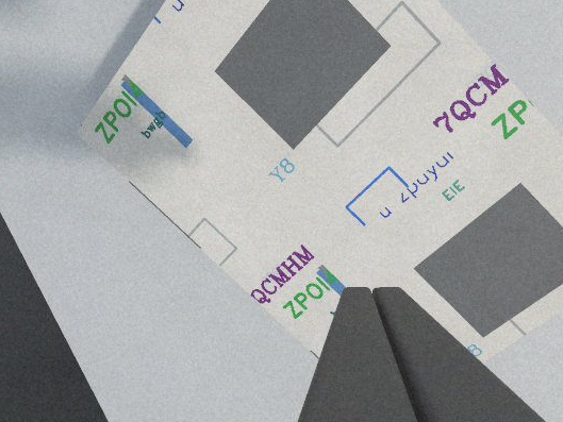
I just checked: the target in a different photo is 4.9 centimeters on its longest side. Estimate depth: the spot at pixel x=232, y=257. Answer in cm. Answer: 19.7 centimeters
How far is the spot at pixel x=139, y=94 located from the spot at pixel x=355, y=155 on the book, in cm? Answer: 10.1 centimeters
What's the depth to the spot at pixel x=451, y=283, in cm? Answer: 17.9 centimeters
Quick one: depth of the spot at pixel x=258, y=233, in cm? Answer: 19.1 centimeters
